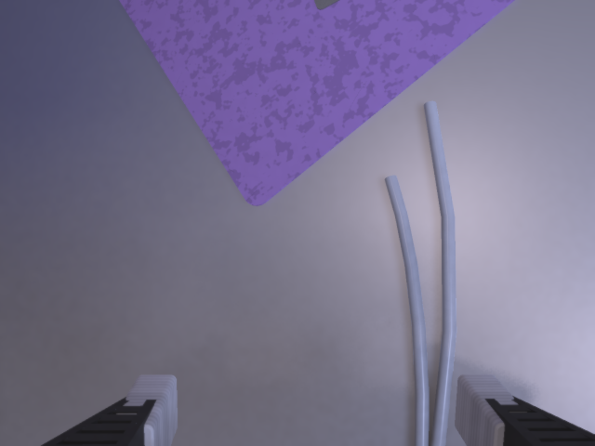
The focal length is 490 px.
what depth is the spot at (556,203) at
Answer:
Approx. 21.3 cm.
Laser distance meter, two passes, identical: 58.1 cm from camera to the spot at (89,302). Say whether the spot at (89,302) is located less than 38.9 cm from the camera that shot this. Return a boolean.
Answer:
False
